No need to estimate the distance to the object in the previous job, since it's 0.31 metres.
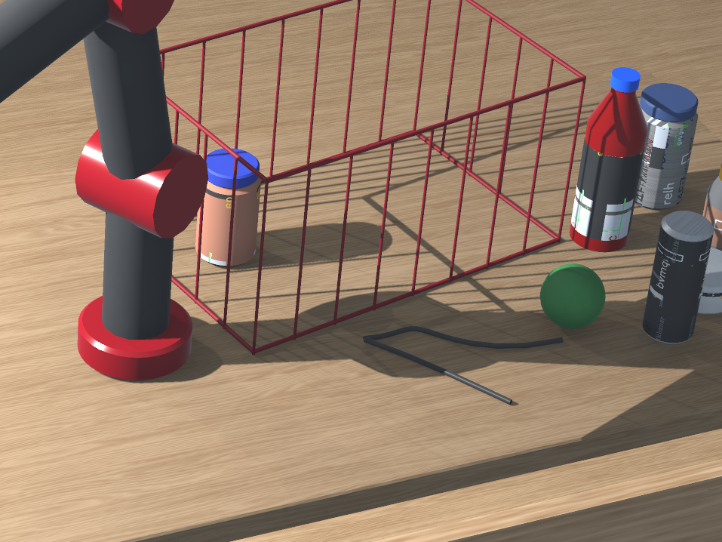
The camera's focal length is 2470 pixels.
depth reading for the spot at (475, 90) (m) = 4.7
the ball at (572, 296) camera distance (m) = 2.49
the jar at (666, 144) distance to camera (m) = 2.68
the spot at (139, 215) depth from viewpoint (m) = 2.29
